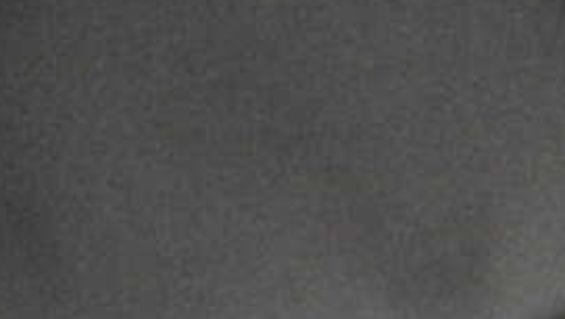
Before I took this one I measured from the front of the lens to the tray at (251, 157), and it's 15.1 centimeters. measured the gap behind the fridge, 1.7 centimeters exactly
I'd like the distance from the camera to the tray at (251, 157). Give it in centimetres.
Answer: 15.1 centimeters
